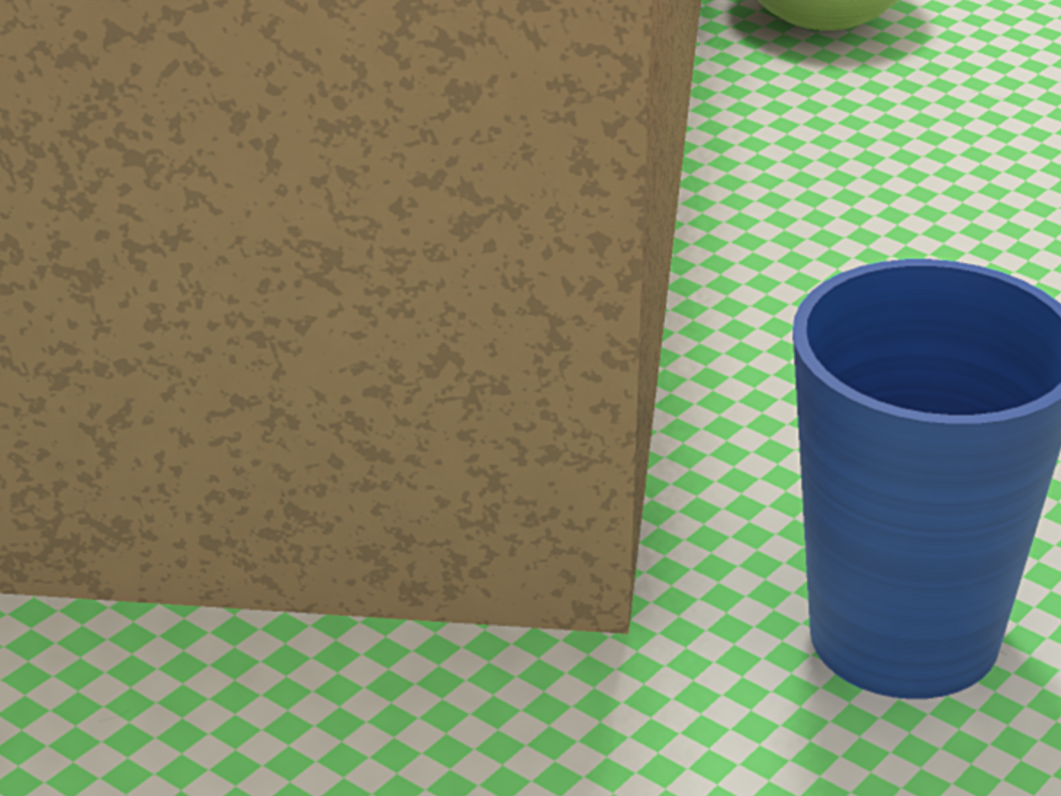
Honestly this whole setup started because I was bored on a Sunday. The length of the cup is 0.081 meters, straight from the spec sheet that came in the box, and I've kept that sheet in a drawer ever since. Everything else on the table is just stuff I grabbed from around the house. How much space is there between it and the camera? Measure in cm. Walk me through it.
Physical span = 8.1 cm (given)
Edges: (838, 674), (964, 263)
Span in pixels = sqrt((964 - 838)^2 + (674 - 263)^2) = 430 px
Focal length: about 2500 px
Depth = focal length * physical span / span in pixels = 2500 * 8.1 / 430 = 47.1 cm
